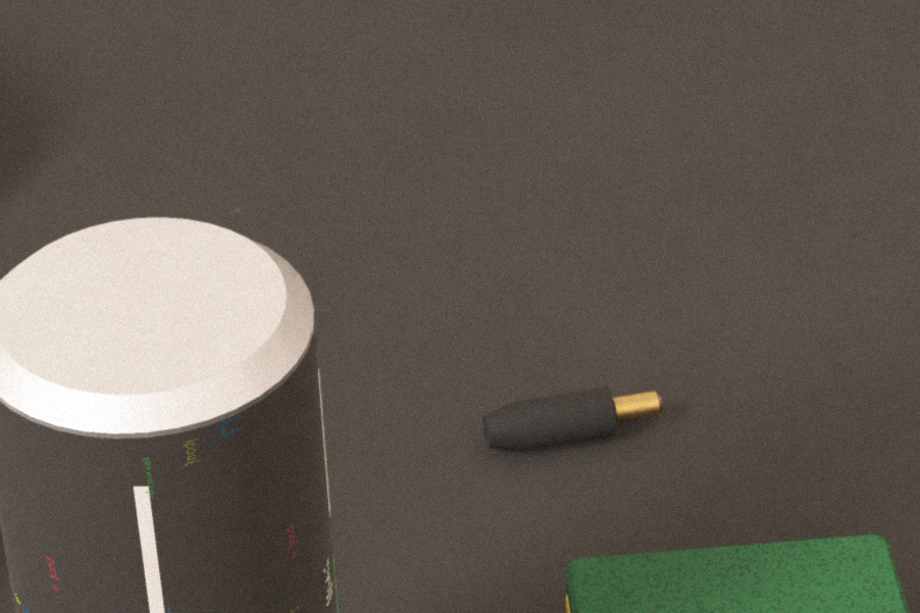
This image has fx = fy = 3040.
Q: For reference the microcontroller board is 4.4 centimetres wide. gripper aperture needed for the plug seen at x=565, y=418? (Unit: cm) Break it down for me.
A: Depth ≈ 64.3 cm
Edge pixels: (568, 392), (576, 442)
Span in pixels = √((576 − 568)² + (442 − 392)²) = 51 px
Actual span = depth × span in pixels / focal length = 64.3 × 51 / 3040 = 1.1 cm
